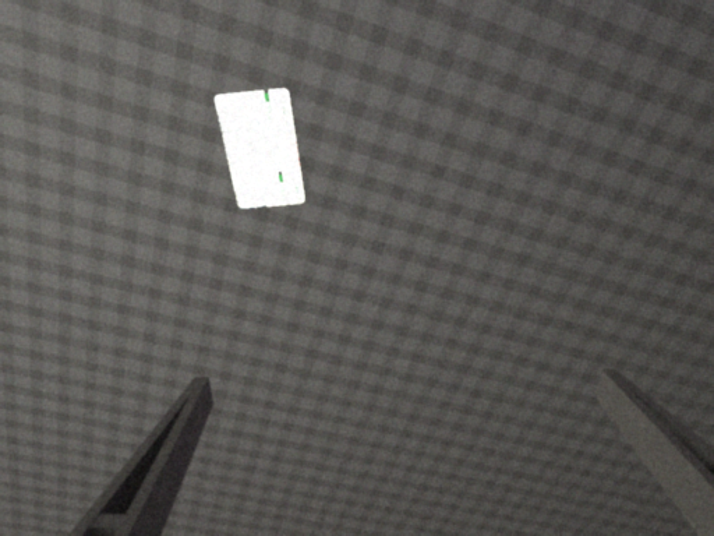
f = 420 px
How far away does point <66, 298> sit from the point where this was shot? about 37.8cm
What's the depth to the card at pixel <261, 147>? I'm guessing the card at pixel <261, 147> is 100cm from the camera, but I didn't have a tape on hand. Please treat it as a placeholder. about 32.3cm
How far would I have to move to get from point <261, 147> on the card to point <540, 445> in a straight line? about 43.5cm
